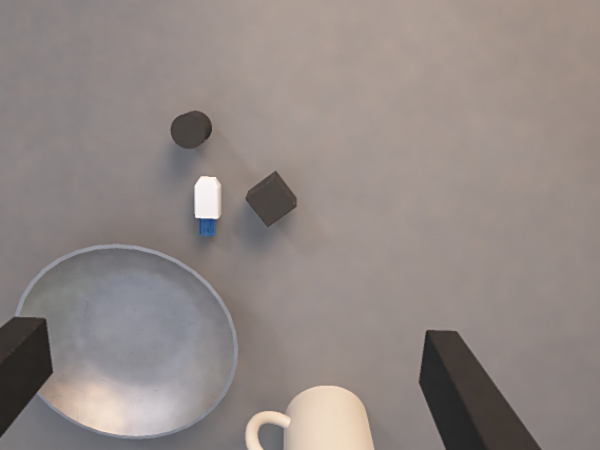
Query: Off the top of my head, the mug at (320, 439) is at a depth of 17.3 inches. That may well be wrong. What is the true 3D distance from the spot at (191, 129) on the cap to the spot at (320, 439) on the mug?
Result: Close to 9.9 inches.
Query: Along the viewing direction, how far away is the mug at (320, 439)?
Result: Looks like 14.7 inches.
